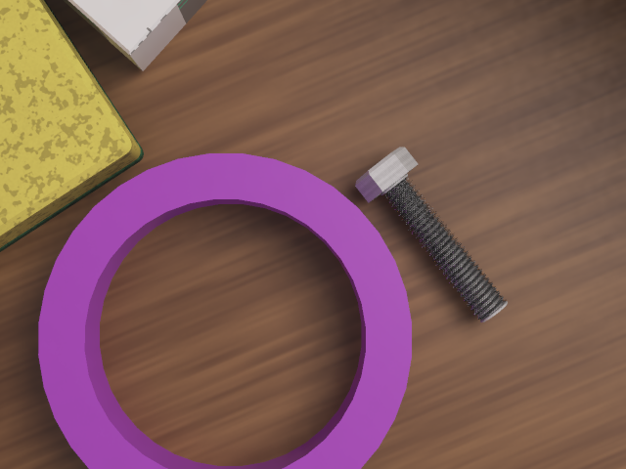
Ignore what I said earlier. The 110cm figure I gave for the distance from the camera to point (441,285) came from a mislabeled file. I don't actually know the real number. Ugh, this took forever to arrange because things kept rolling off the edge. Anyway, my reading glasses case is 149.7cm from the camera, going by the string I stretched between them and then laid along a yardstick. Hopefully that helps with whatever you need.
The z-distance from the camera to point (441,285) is 35.5cm.
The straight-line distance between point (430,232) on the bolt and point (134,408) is 9.9cm.
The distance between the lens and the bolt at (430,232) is 34.4cm.
